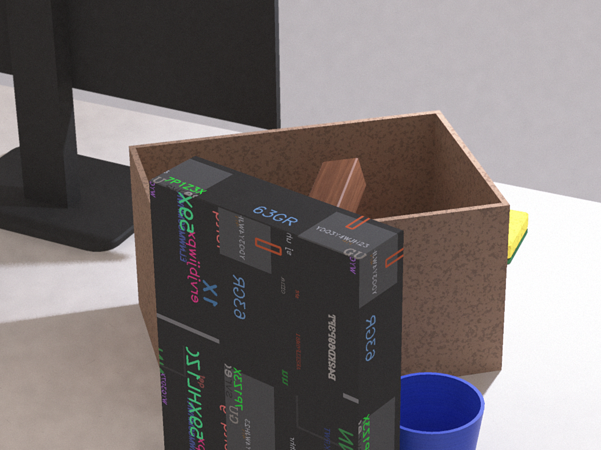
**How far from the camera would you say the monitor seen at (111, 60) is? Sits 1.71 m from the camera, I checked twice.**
1.71 m.

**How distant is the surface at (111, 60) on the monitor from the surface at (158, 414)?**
0.39 m.

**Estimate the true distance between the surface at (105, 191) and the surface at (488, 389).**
0.5 m.

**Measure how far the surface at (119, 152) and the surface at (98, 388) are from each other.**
0.45 m.

